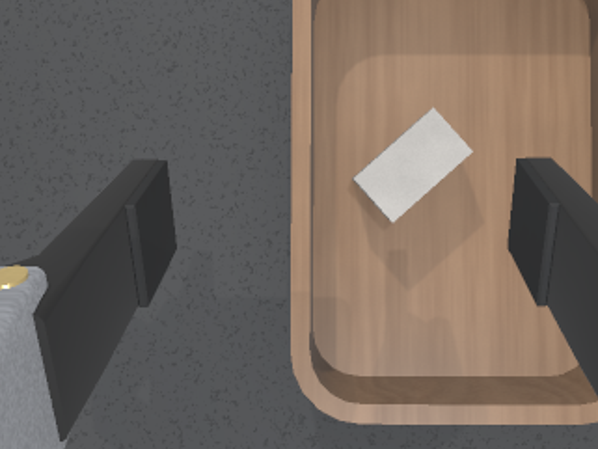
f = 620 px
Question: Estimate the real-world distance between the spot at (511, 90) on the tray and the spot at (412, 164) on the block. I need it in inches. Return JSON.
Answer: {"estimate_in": 2.6}

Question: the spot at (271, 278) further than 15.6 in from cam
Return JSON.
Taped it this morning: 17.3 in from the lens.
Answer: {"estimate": true}

